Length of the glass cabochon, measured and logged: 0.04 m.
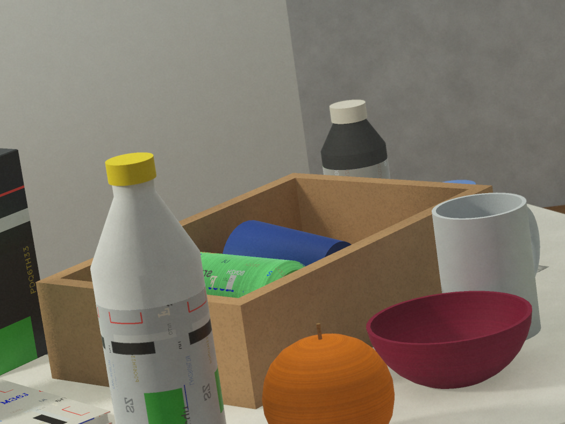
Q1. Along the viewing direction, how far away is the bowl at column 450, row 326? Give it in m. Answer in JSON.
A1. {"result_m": 1.66}

